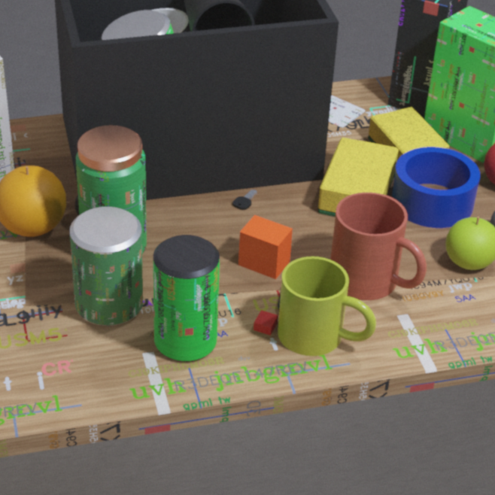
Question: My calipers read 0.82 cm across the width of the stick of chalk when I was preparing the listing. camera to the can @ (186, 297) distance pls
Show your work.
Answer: True size ≈ 6.4 cm
Endpoints: (153, 298), (217, 298)
Size in the image = 217 - 153 = 64 px
Focal length ≈ 1190 px
Distance = focal length * true size / size in the image = 1190 * 6.4 / 64 = 119.0 cm
